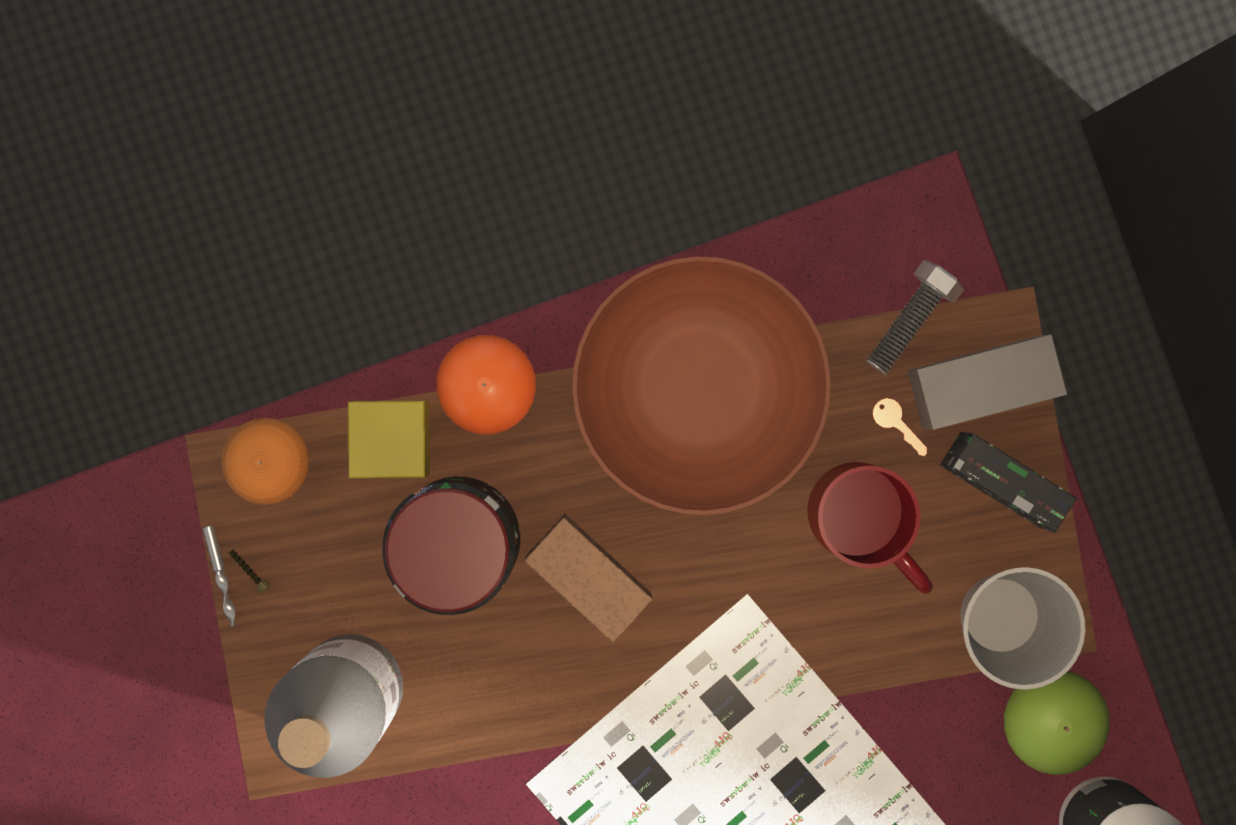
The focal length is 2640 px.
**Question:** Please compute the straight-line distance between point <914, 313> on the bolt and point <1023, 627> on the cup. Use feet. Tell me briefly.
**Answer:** The distance is about 0.8 ft.

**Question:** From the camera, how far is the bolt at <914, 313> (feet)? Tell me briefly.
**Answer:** It's 6.2 ft away.

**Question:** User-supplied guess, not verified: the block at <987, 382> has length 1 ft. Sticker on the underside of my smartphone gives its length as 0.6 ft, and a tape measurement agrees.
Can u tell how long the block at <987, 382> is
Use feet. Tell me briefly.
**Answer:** Around 0.3 ft long.

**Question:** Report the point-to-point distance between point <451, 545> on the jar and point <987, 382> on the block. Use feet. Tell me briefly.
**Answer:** Somewhere around 1.3 ft.

